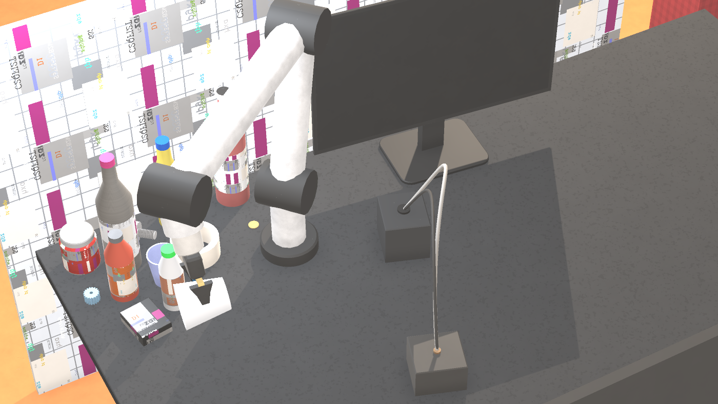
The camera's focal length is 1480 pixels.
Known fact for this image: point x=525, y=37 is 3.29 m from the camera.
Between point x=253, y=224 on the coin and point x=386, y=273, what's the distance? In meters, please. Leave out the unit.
0.33
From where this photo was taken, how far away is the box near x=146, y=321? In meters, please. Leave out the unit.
3.01
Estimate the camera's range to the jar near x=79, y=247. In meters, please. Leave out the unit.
3.08
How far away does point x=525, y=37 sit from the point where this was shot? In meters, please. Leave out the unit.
3.29
